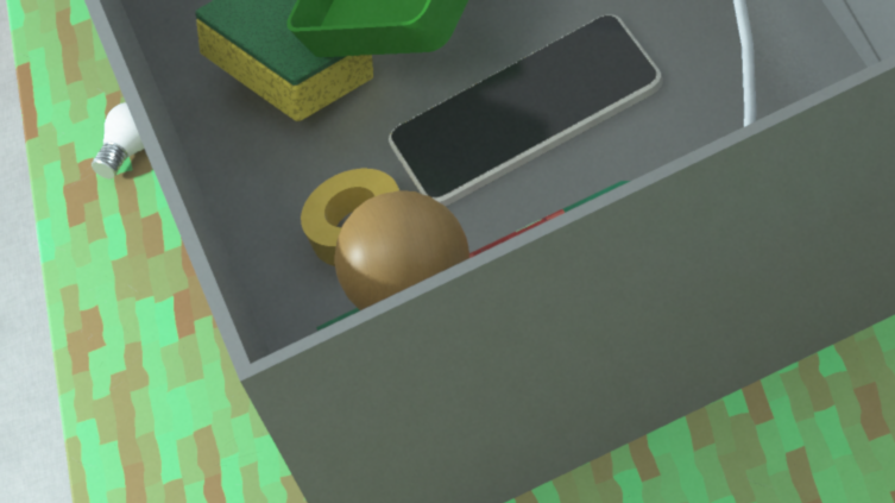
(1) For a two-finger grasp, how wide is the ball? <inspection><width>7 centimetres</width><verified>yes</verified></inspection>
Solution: 7 centimetres.
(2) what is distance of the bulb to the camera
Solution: 210 centimetres.
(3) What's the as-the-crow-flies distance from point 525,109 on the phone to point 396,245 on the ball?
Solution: 26 centimetres.
